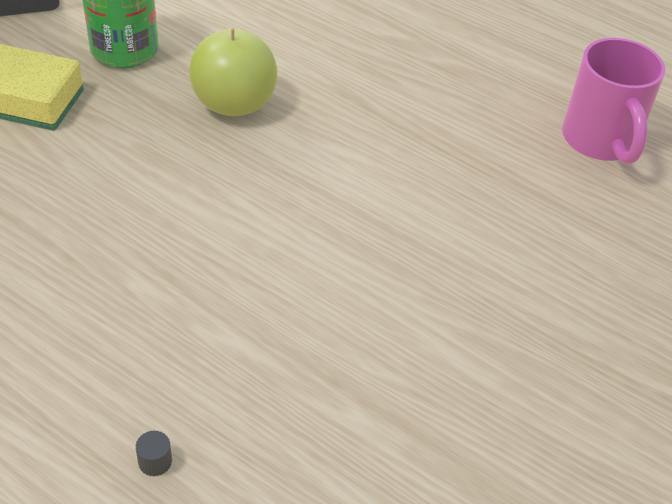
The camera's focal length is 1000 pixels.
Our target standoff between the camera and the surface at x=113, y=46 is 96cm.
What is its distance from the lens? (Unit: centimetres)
85.9
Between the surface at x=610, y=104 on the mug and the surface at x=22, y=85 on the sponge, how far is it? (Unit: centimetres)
47.2
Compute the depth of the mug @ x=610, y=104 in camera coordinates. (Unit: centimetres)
79.7
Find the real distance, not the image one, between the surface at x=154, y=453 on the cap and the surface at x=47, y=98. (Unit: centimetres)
33.5
